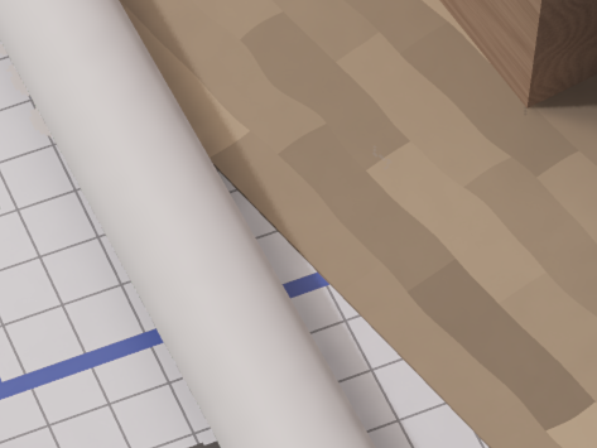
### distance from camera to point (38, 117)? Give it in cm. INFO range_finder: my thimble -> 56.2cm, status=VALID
63.3

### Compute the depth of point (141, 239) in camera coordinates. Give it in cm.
58.9

